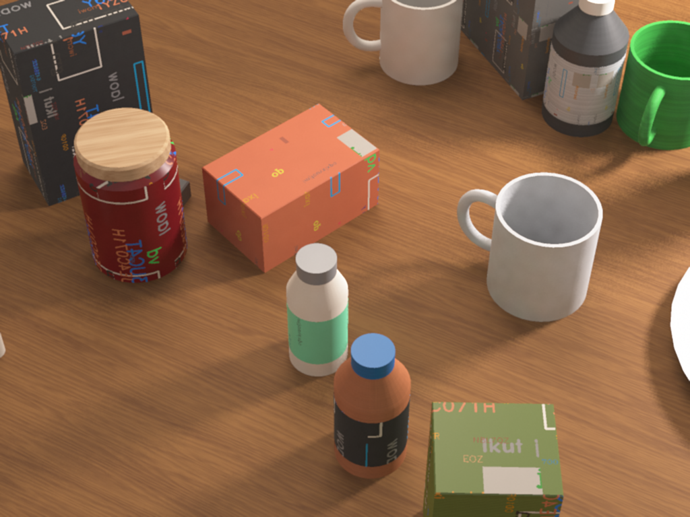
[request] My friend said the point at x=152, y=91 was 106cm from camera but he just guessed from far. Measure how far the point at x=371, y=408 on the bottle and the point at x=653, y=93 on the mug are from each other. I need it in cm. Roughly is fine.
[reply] Roughly 43cm.
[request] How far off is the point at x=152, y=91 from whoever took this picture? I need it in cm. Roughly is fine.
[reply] Roughly 123cm.
